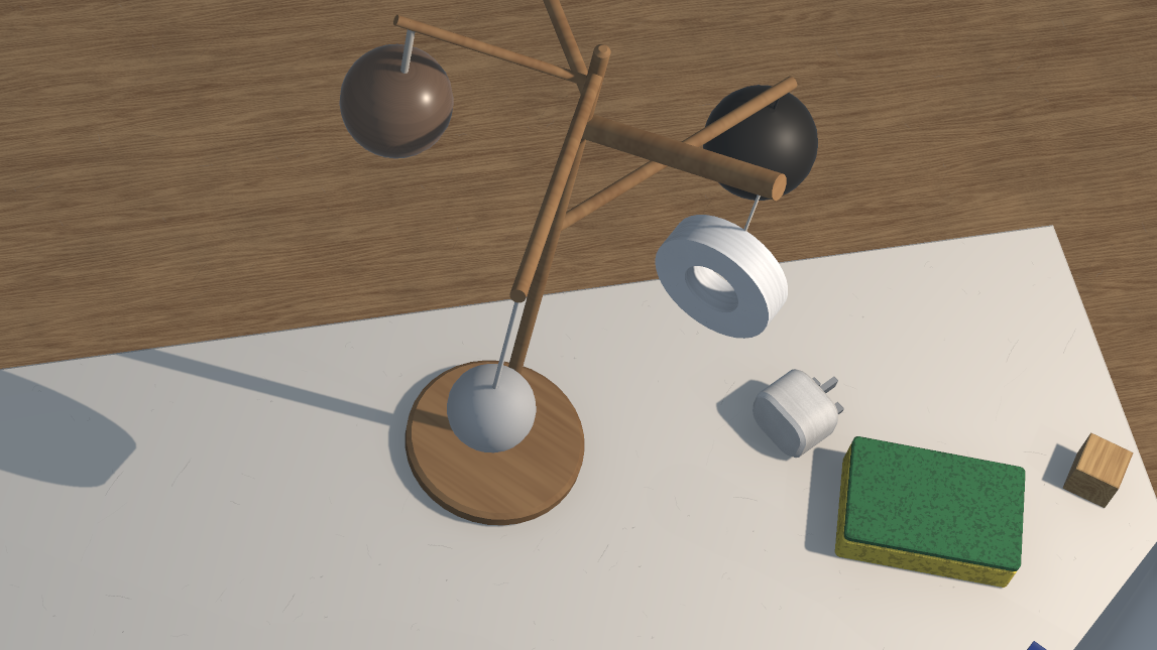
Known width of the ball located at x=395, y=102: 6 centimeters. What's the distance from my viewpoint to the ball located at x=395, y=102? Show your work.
Actual size = 6.0 cm (as stated)
Edges: (356, 61), (436, 141)
Apparent size = √((436 - 356)² + (141 - 61)²) = 113 px
Focal length ≈ 2710 px
Depth = focal length × actual size / apparent size = 2710 × 6.0 / 113 = 143.9 cm
